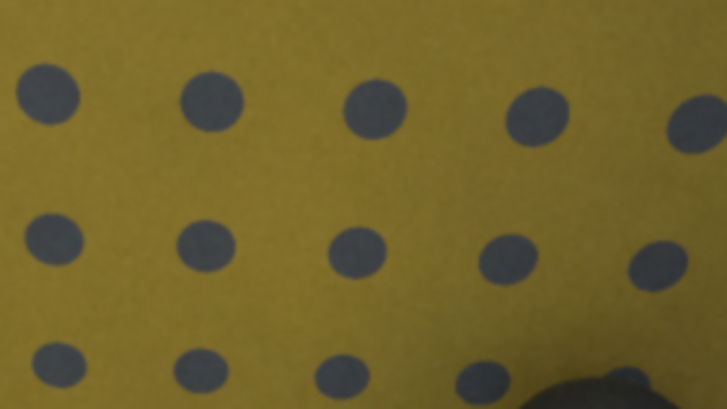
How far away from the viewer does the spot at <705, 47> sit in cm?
25.4cm

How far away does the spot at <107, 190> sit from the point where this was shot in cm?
24.6cm

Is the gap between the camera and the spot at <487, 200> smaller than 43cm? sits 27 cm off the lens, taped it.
Yes

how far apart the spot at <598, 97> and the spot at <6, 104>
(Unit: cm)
17.4cm

